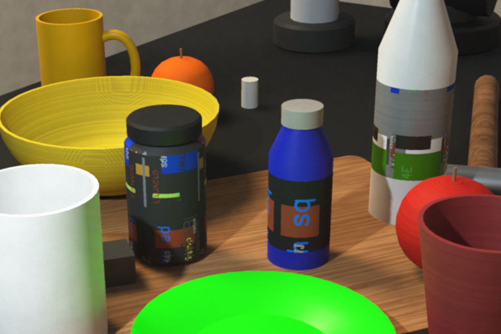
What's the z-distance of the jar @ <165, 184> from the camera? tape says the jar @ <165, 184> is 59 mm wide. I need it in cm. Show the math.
Actual span ≈ 5.9 cm (as stated)
Opposite edges: (126, 187), (205, 183)
Span in pixels = √((205 - 126)² + (187 - 183)²) = 79 px
Focal length ≈ 1010 px
Distance from the camera = focal length × actual span / span in pixels = 1010 × 5.9 / 79 = 75.4 cm
